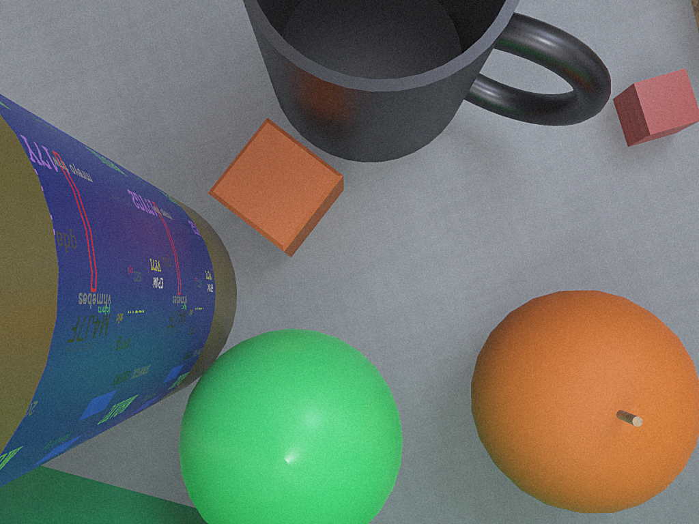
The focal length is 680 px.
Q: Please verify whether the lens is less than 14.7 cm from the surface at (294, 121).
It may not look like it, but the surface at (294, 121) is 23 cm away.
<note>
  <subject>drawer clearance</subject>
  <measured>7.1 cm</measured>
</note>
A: no
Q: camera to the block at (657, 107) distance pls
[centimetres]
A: 22.5 cm
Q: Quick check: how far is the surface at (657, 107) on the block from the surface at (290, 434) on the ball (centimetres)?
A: 15.9 cm
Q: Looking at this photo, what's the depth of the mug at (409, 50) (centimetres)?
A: 24 cm
